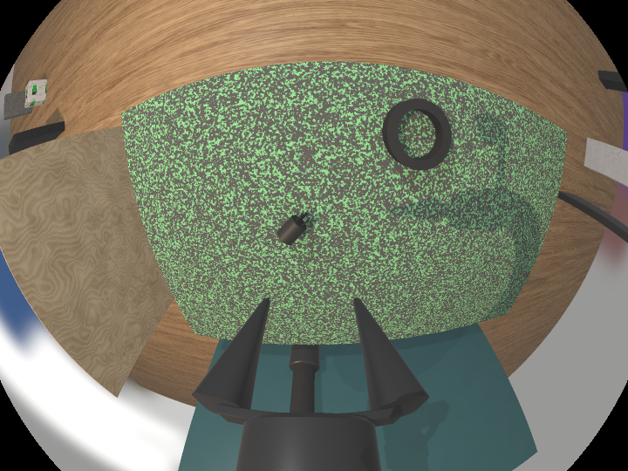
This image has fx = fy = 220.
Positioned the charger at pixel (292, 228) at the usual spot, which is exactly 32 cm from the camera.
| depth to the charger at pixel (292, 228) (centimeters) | 32 |
